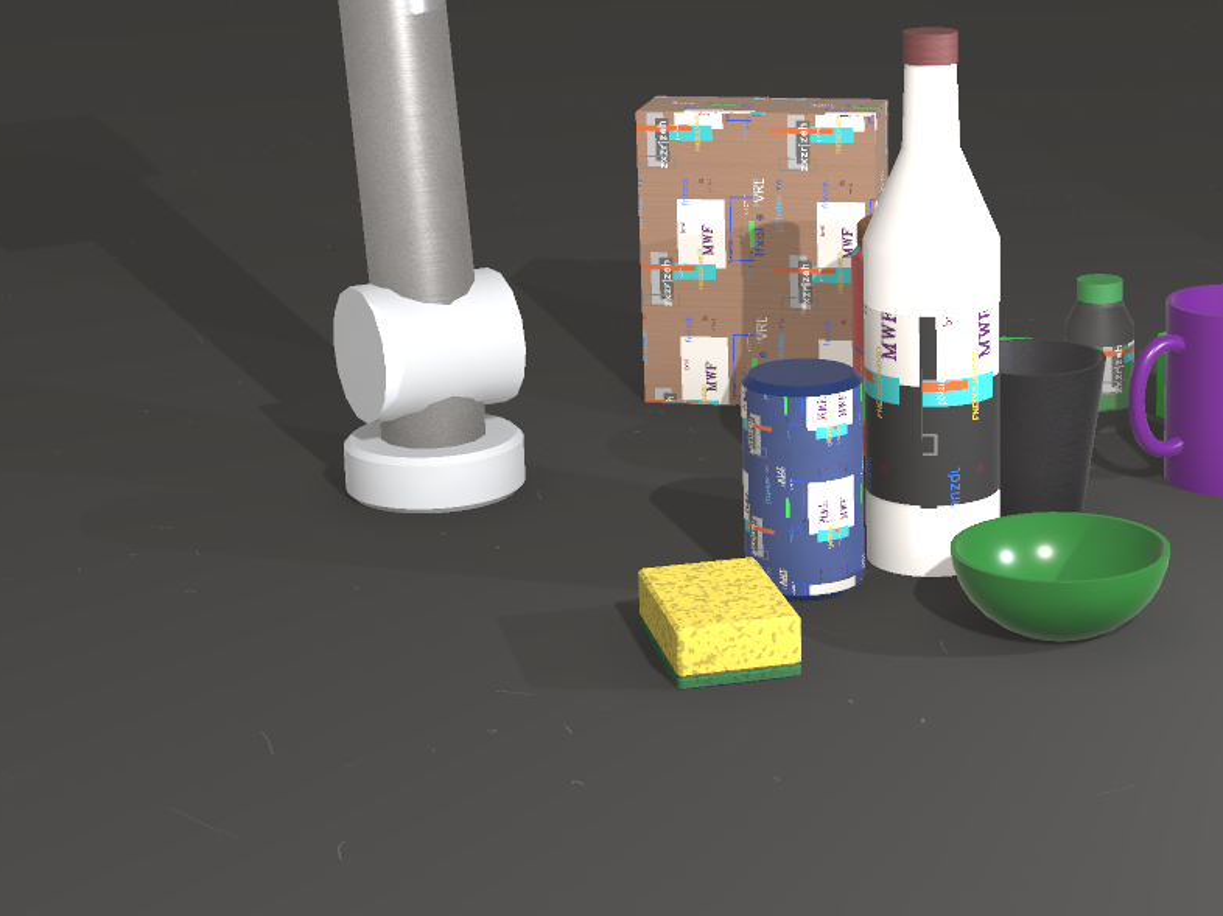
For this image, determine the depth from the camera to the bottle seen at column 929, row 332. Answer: Relative to the camera, the bottle seen at column 929, row 332 sits at a depth of 5 feet.
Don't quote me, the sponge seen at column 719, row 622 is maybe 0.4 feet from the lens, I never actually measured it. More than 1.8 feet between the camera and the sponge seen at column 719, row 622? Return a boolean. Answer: true
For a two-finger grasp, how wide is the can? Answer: The width across the can works out to 0.2 feet.
